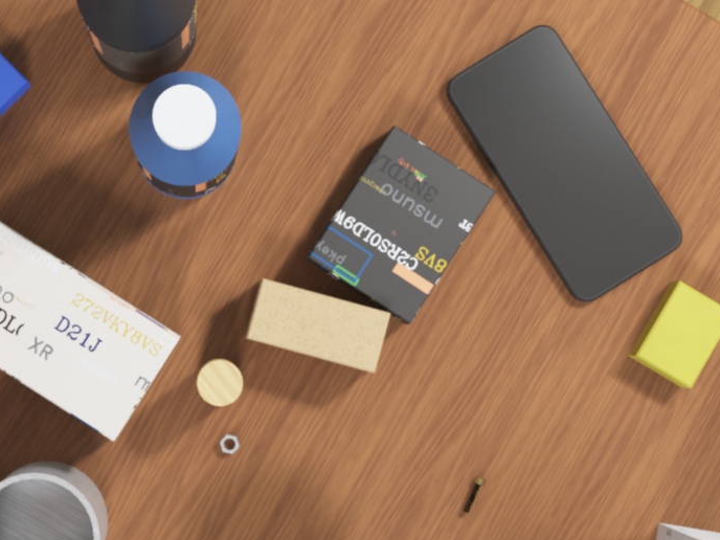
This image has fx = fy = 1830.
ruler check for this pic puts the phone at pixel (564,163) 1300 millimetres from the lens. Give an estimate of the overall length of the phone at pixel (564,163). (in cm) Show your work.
Depth ≈ 130.0 cm (your figure)
Opposite edges: (494, 51), (635, 276)
Span in pixels = √((635 - 494)² + (276 - 51)²) = 266 px
Actual span = depth · span in pixels / focal length = 130.0 · 266 / 1830 = 18.9 cm
